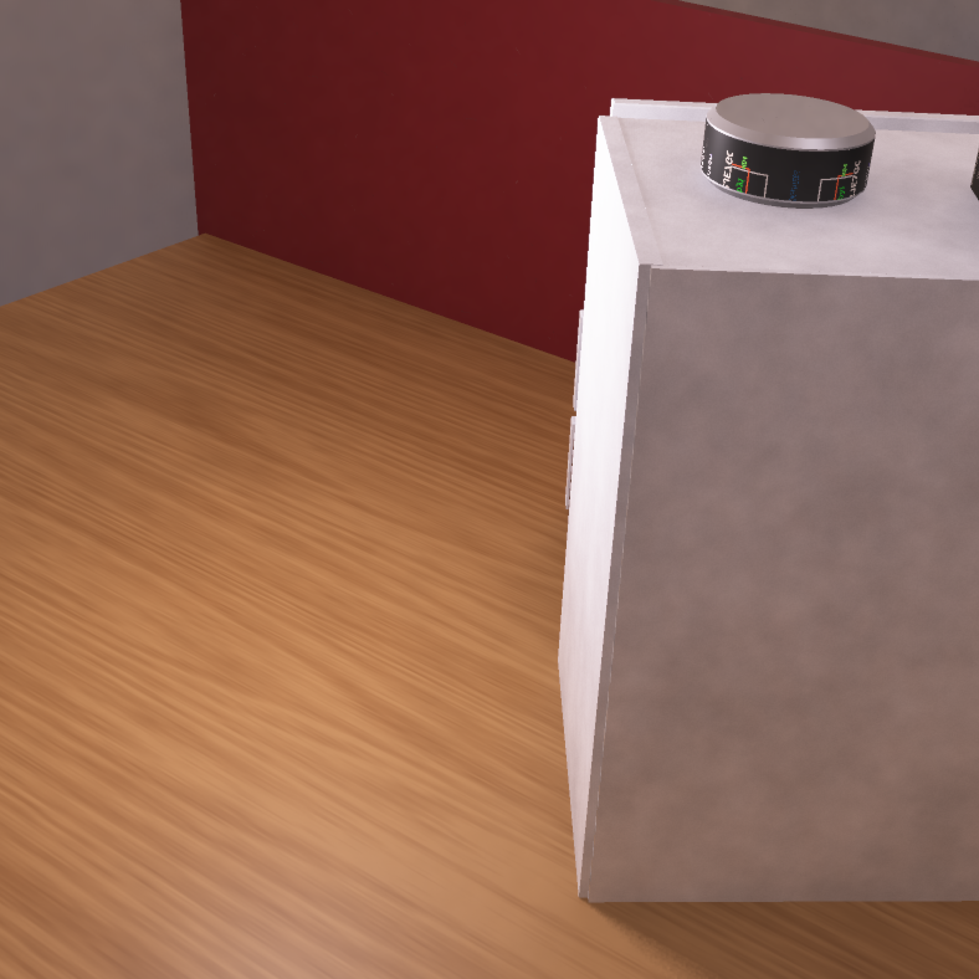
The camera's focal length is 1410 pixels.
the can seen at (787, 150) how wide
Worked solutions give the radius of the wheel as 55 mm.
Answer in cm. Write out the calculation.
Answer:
Distance from the camera ≈ 69.2 cm
Edge pixels: (703, 140), (869, 161)
Apparent size = sqrt((869 - 703)^2 + (161 - 140)^2) = 167 px
Real size = distance from the camera * apparent size / focal length = 69.2 * 167 / 1410 = 8.2 cm
